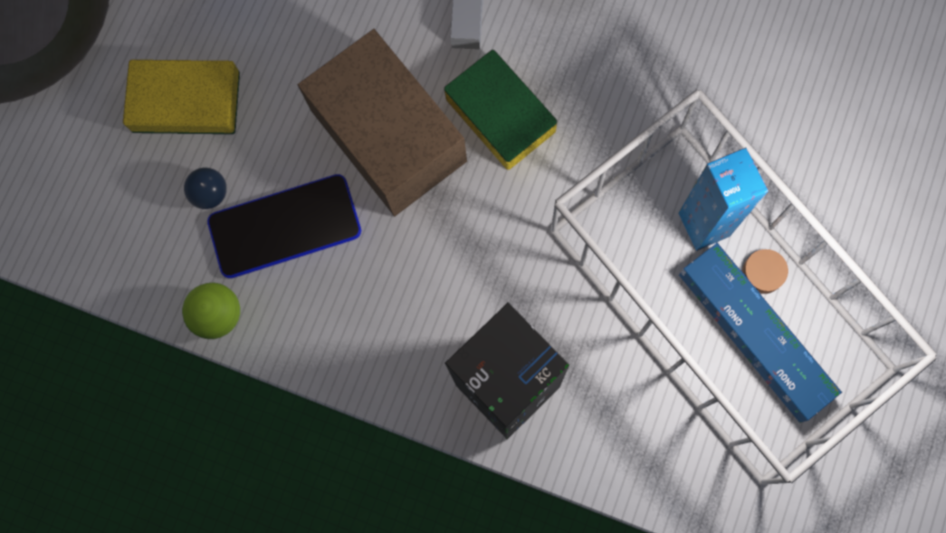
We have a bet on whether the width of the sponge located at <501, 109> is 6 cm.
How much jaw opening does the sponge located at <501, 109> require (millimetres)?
72 millimetres
